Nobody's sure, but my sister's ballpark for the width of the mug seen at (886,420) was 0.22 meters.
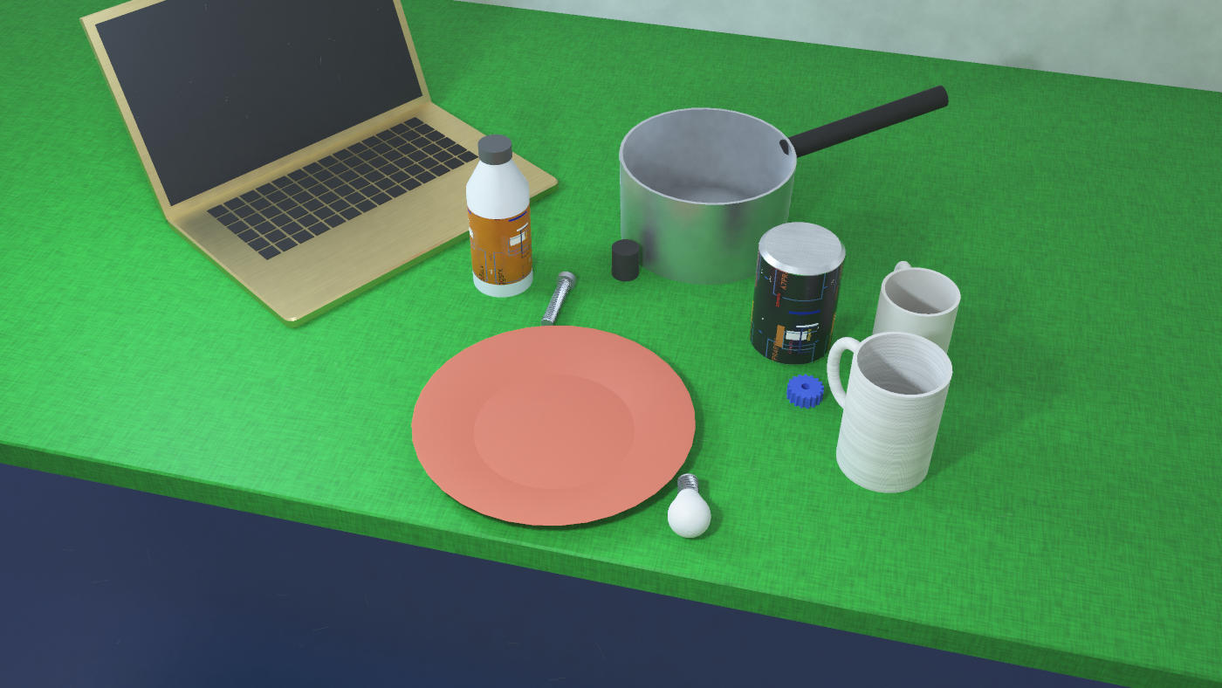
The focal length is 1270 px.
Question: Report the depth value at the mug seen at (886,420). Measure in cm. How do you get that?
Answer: True span ~ 7.5 cm
Endpoints: (843, 412), (942, 412)
Span in the image = 942 - 843 = 99 px
Depth = focal length * true span / span in the image = 1270 * 7.5 / 99 = 96.2 cm
